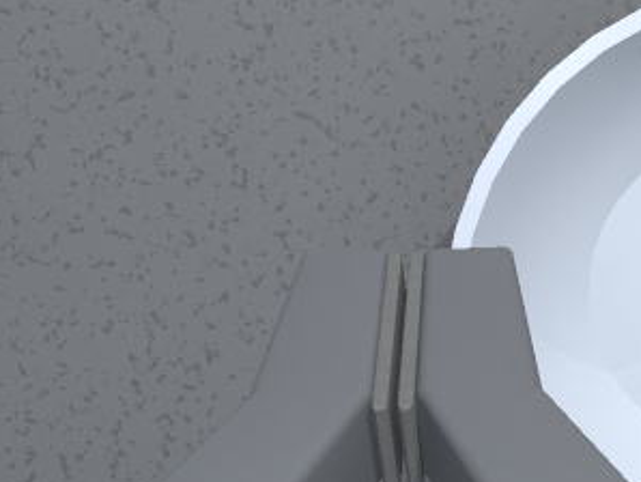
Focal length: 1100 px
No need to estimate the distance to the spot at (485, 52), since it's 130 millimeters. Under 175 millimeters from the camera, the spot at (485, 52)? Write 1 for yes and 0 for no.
1
